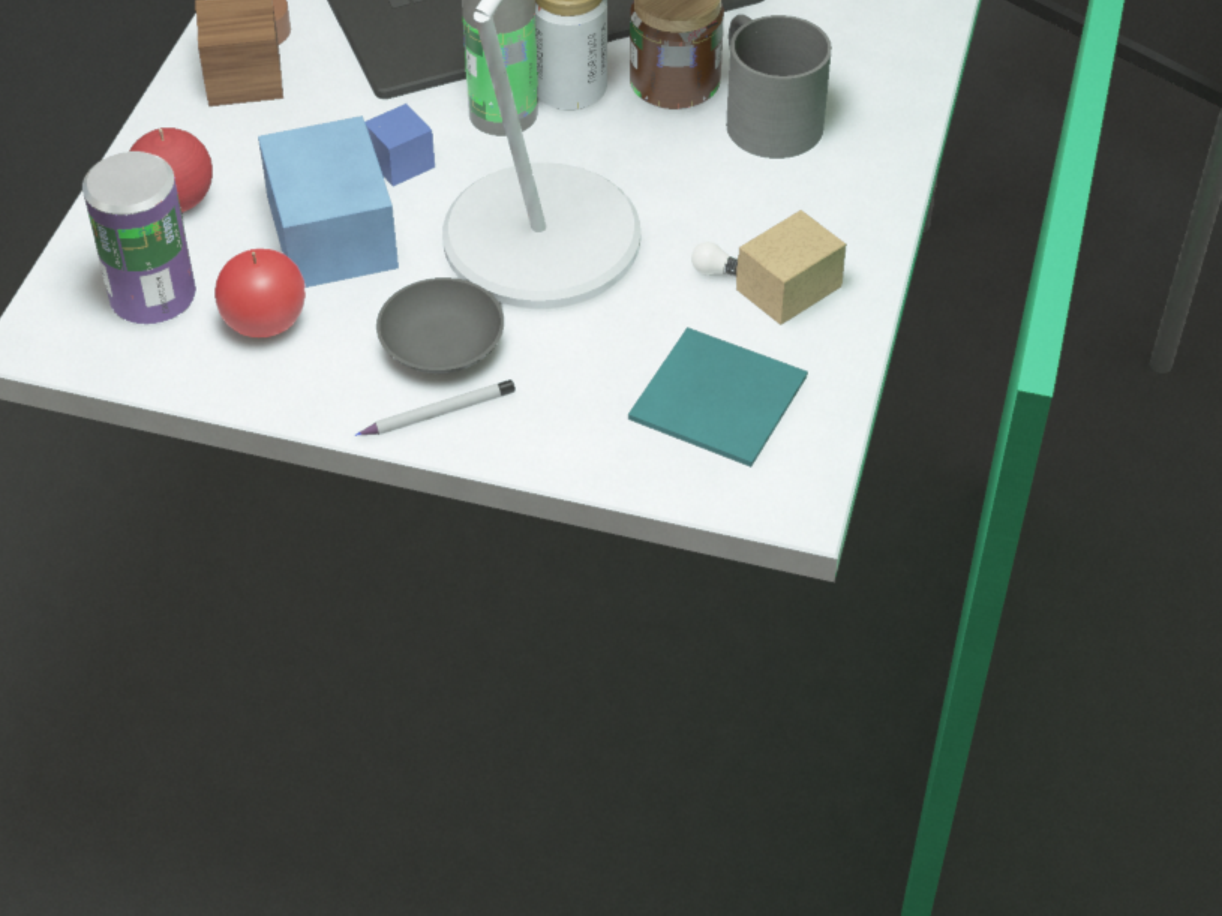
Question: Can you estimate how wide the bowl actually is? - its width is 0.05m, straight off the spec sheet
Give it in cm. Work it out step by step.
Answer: Real size ≈ 5.0 cm (your figure)
So the width is 5.0 cm.
